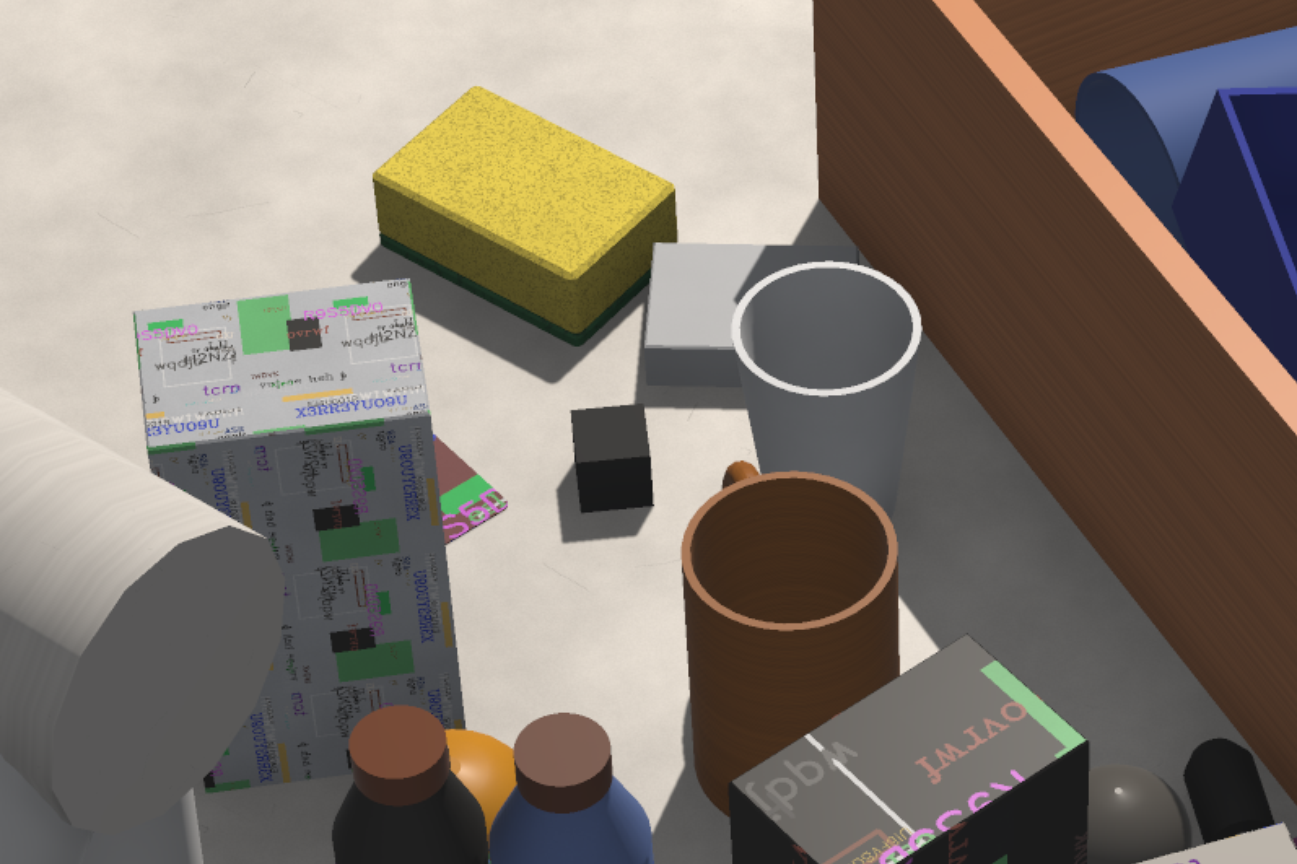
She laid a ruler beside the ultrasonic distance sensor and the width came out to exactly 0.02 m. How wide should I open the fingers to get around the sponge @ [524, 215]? 0.07 m.
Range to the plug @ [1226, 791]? 1.77 m.
